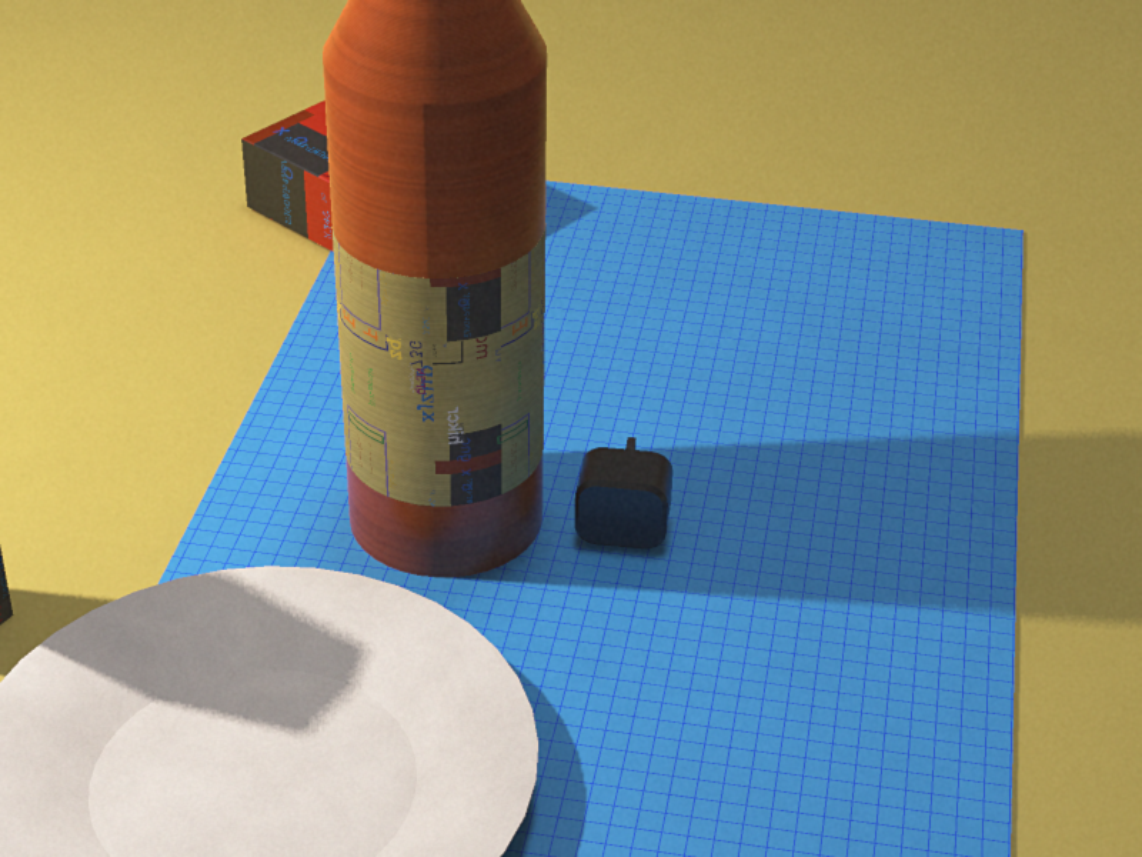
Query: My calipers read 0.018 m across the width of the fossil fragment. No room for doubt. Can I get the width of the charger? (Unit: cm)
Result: 4.1
